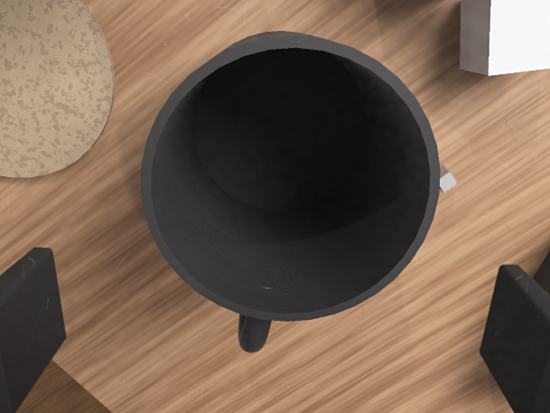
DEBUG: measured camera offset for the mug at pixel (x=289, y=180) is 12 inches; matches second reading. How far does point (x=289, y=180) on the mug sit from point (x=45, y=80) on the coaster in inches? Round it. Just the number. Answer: 6
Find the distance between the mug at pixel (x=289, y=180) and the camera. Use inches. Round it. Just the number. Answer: 12
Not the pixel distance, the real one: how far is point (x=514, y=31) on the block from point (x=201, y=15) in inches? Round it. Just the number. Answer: 7
